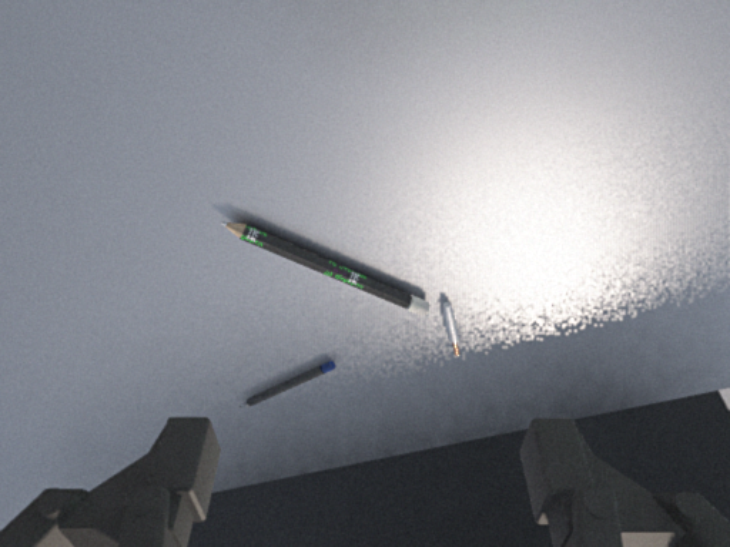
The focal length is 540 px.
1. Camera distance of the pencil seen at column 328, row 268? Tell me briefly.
34.1 centimetres from the camera.
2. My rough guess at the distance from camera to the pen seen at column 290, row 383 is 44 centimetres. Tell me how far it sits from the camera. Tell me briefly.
Estimated at 43.1 centimetres.
